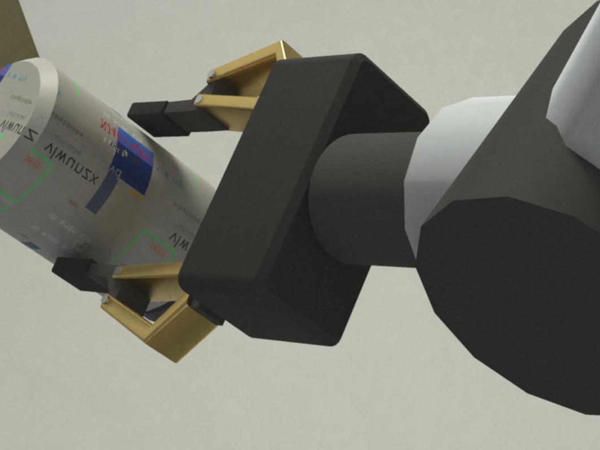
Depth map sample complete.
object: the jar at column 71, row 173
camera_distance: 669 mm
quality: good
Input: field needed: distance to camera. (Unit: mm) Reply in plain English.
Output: The camera is separated from the jar at column 71, row 173 by 669 mm.
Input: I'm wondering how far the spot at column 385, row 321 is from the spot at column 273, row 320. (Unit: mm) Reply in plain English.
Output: A straight line from the spot at column 273, row 320 to the spot at column 385, row 321 would be 1497 mm long.
